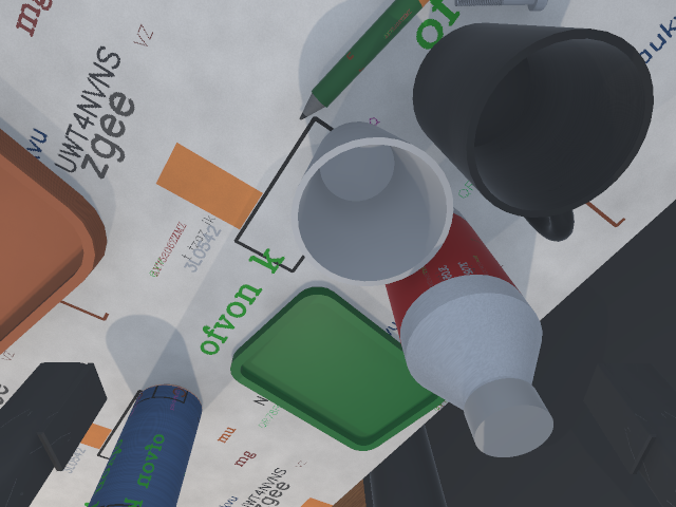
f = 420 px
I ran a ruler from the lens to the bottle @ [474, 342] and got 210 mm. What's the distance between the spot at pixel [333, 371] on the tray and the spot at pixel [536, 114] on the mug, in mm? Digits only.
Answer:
279
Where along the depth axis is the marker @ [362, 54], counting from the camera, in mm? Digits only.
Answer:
262
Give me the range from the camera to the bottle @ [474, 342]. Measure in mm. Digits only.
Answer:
210
